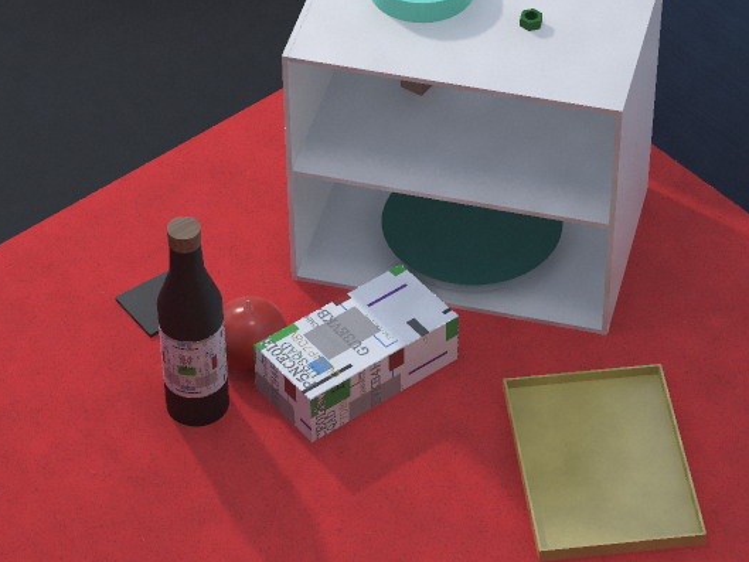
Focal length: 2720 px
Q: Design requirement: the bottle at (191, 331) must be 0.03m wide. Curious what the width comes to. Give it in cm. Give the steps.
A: Distance from the camera ≈ 248.3 cm
Edge pixels: (159, 323), (223, 318)
Size in pixels = √((223 - 159)² + (323 - 318)²) = 64 px
True size = distance from the camera · size in pixels / focal length = 248.3 · 64 / 2720 = 5.8 cm
